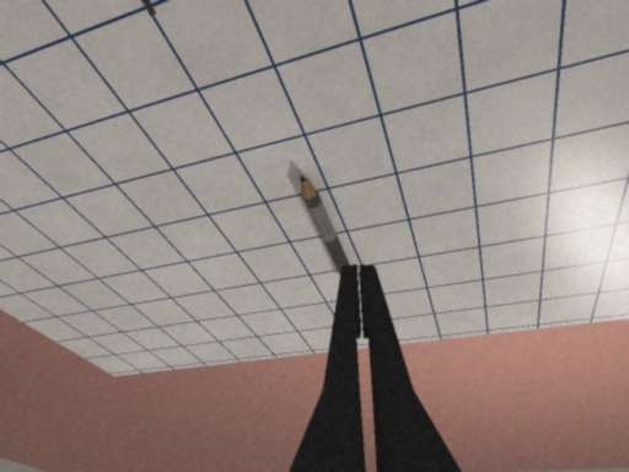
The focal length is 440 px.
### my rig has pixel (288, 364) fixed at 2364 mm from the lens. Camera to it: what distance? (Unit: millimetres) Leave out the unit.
2364

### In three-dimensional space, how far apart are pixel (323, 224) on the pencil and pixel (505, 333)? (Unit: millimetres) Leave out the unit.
1986

